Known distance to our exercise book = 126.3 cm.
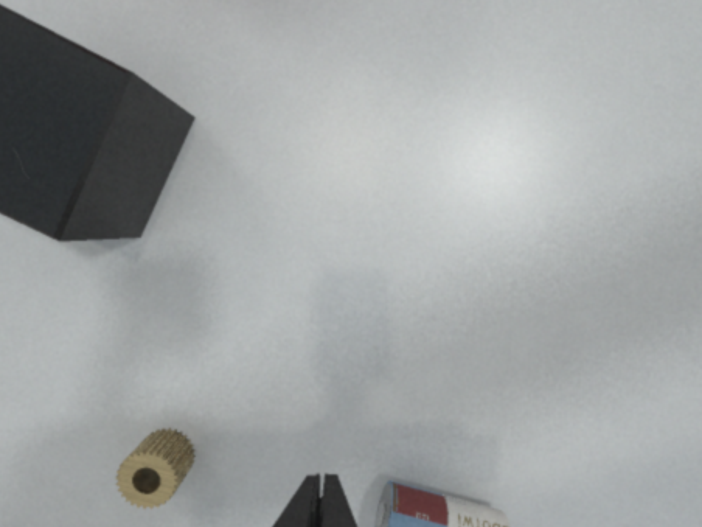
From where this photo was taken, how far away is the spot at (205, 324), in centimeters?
That's 18.3 cm.

